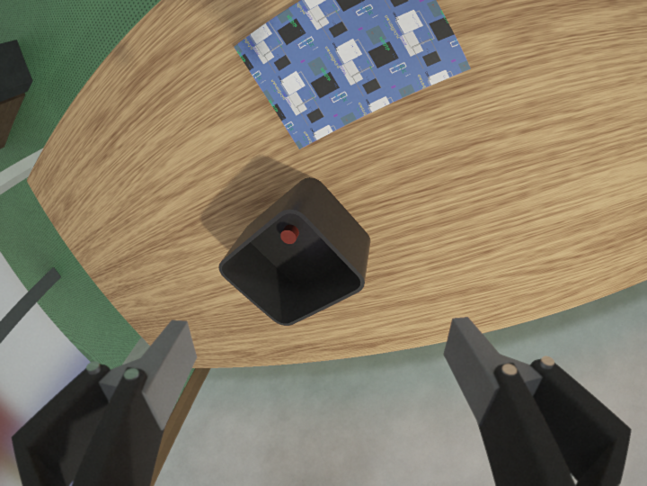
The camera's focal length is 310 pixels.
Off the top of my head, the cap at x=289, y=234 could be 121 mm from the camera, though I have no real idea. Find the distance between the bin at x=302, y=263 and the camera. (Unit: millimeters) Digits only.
386
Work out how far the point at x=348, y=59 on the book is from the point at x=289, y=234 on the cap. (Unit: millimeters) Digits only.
195
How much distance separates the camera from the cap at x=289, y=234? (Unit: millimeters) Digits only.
349
